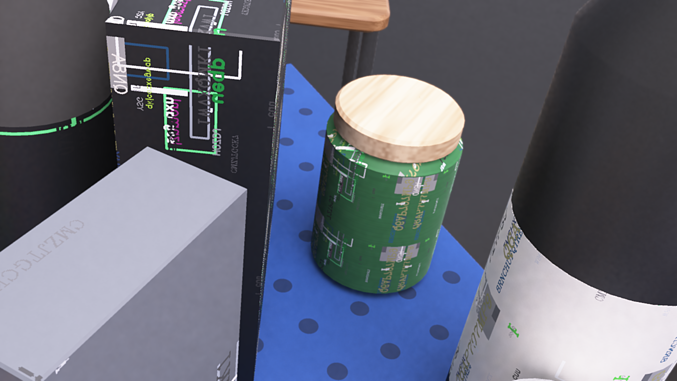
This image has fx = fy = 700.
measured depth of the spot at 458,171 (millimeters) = 1676
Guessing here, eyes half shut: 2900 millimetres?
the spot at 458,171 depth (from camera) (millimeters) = 1676
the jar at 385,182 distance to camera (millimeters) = 388
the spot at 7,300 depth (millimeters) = 179
